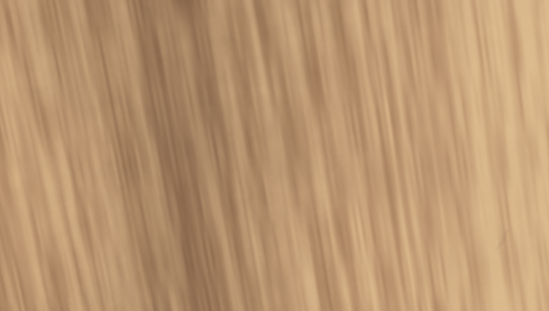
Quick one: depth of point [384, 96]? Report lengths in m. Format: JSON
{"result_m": 0.136}
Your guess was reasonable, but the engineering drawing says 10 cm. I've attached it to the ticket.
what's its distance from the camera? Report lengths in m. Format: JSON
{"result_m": 0.1}
